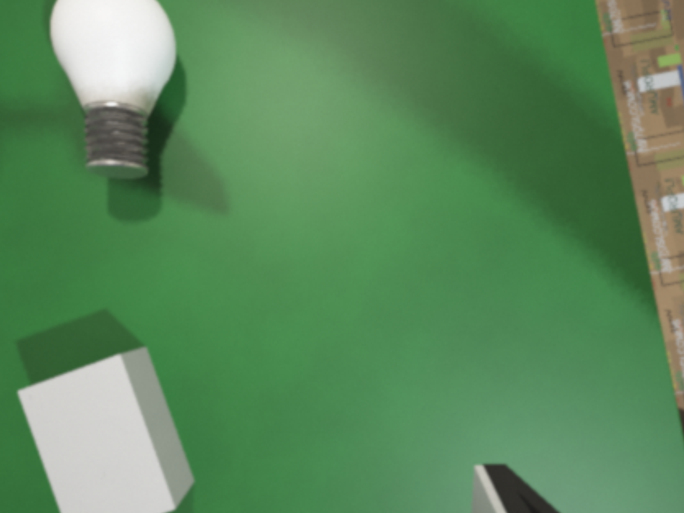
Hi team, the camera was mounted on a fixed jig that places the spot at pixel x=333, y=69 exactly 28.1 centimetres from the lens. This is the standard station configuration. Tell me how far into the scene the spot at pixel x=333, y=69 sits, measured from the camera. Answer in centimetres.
28.1 centimetres
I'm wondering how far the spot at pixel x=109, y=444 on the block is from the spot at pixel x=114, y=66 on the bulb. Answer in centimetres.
17.4 centimetres
